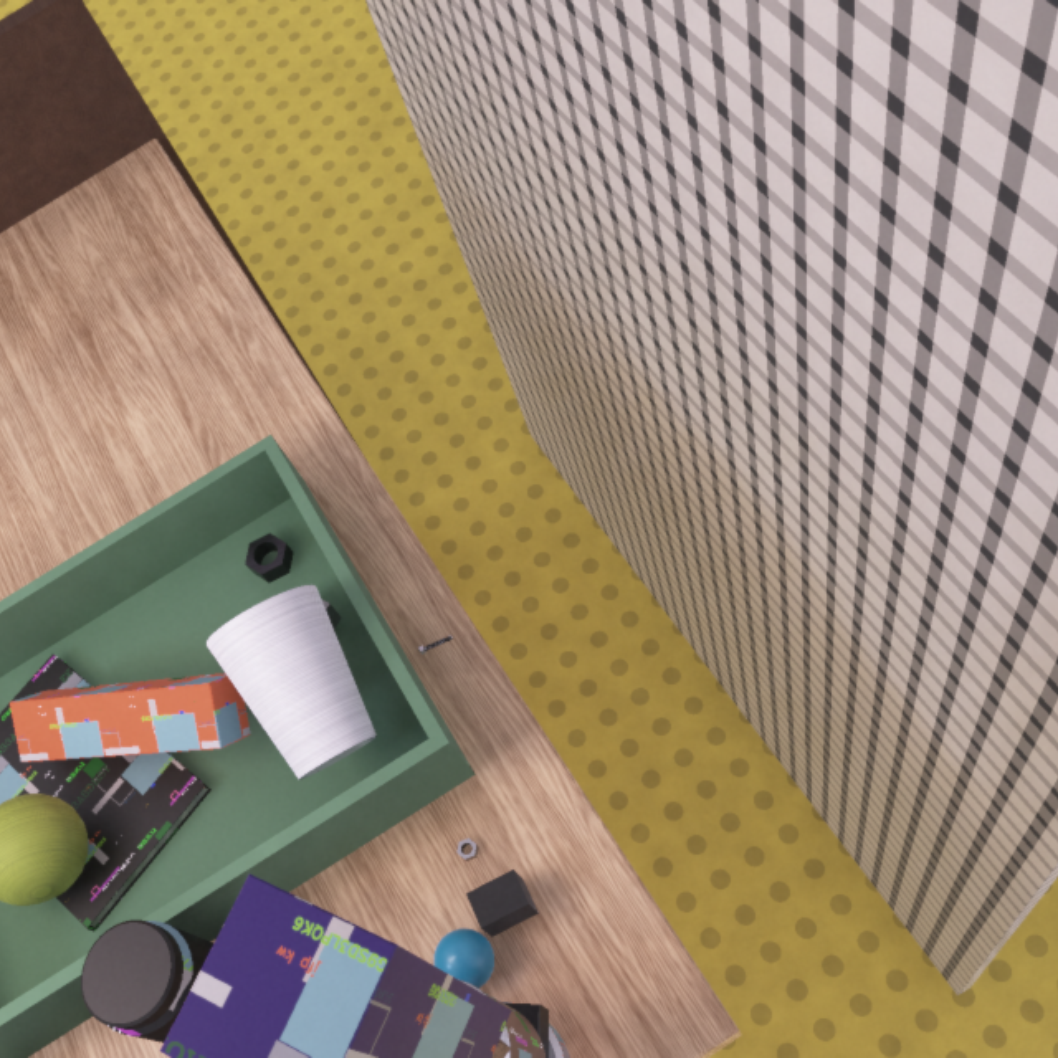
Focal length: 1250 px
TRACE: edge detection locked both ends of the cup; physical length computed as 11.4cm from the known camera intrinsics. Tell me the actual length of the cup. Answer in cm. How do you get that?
True size: about 11.4 cm, as given
Answer: 11.4 cm
